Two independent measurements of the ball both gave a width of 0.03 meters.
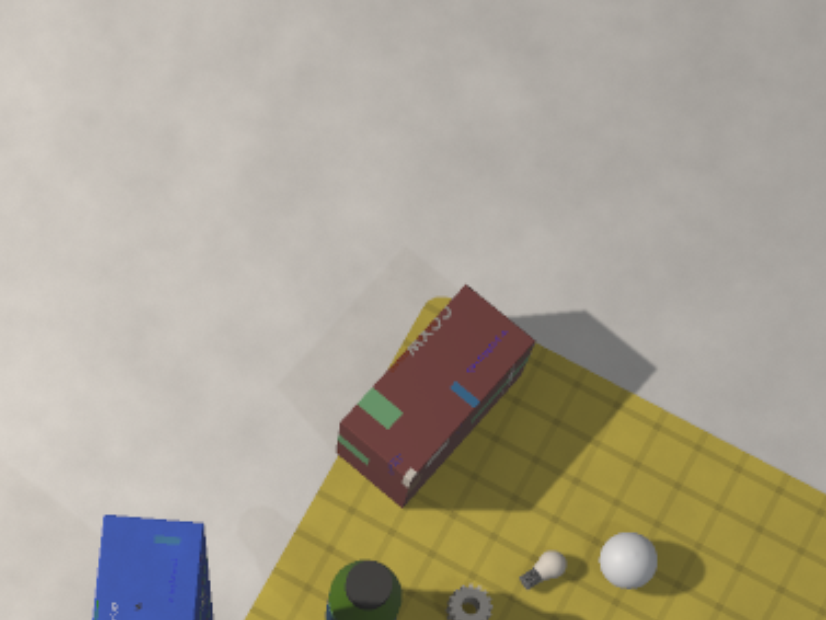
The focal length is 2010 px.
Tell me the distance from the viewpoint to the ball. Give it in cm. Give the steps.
Physical size: about 3.0 cm (your figure)
Endpoints: (601, 560), (656, 560)
Size in the image = 656 - 601 = 55 px
Distance = focal length * physical size / size in the image = 2010 * 3.0 / 55 = 109.6 cm
